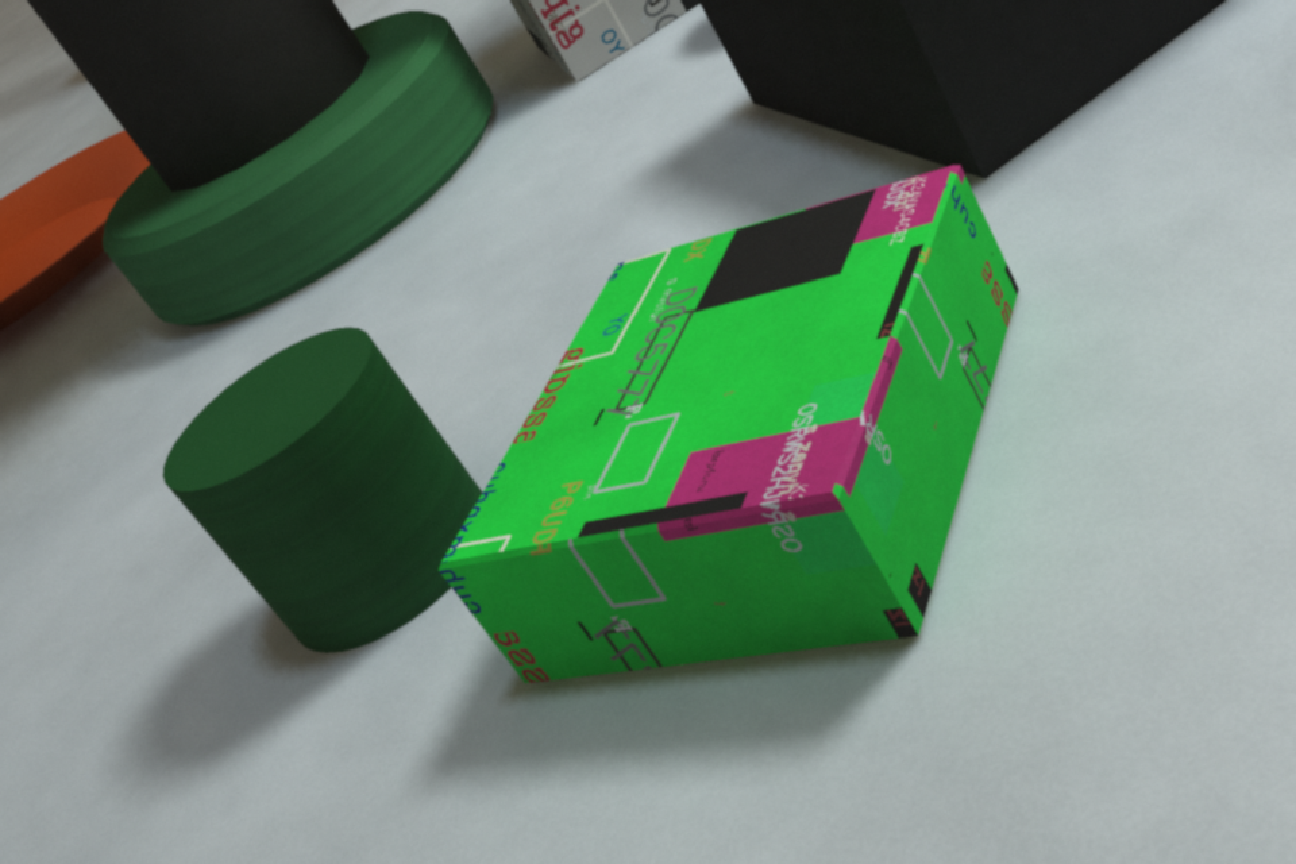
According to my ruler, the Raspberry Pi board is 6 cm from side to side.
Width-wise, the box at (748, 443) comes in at 9.1 cm.
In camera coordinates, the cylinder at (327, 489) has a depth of 29.2 cm.
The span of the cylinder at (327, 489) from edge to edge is 4.5 cm.
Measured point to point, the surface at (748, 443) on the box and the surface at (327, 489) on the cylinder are 9 cm apart.
